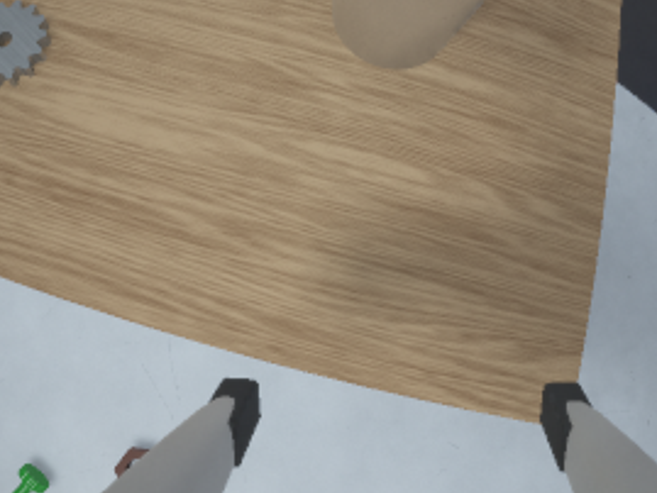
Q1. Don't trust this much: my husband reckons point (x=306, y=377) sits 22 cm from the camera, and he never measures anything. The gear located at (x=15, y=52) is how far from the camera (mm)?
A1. 283 millimetres.

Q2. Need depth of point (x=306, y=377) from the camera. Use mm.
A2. 276 millimetres.

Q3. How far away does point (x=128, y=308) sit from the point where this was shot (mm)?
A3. 273 millimetres.

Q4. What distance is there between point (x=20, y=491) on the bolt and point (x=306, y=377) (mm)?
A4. 137 millimetres.

